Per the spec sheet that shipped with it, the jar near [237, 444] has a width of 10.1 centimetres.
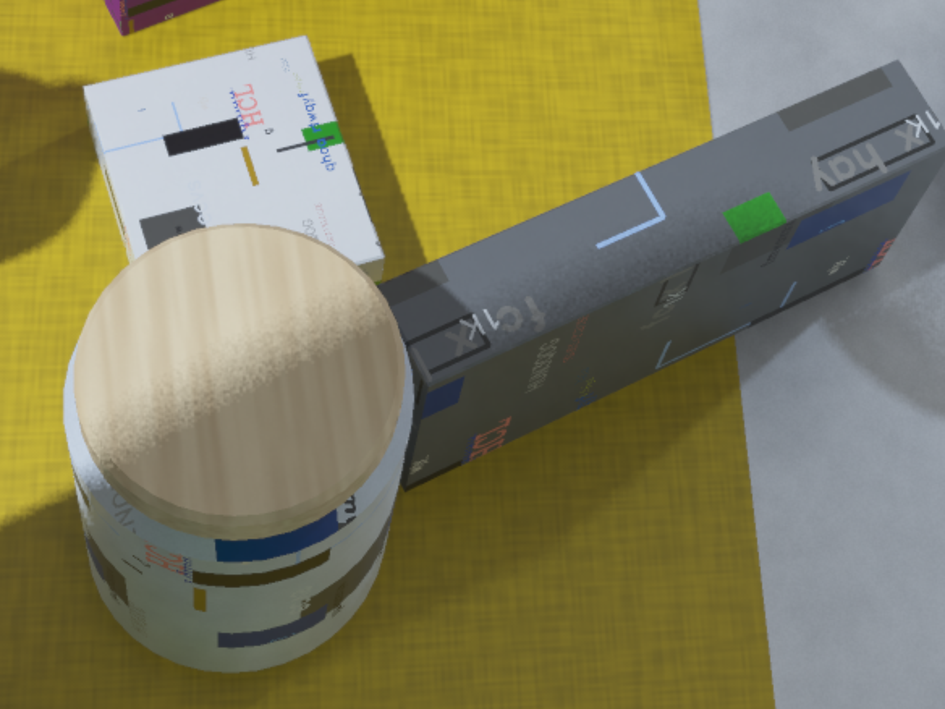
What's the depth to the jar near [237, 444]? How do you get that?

Physical size = 10.1 cm (from the question)
Edge pixels: (64, 413), (398, 480)
Size in the image = √((398 − 64)² + (480 − 413)²) = 341 px
Focal length ≈ 2140 px
Distance from the camera = focal length × physical size / size in the image = 2140 × 10.1 / 341 = 63.4 cm
